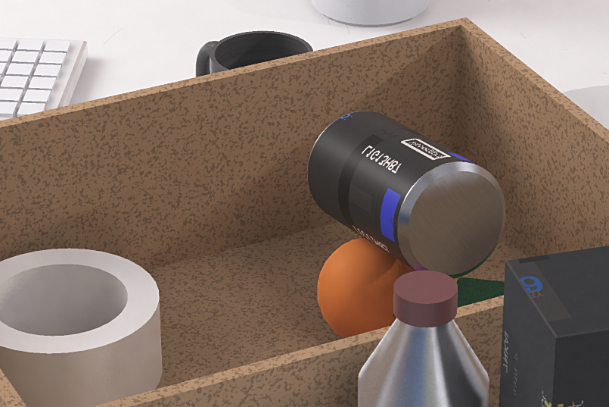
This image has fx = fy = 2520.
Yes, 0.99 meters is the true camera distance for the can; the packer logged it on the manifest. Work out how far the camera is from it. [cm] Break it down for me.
Depth ≈ 99.0 cm, as given
So the depth is 99.0 cm.
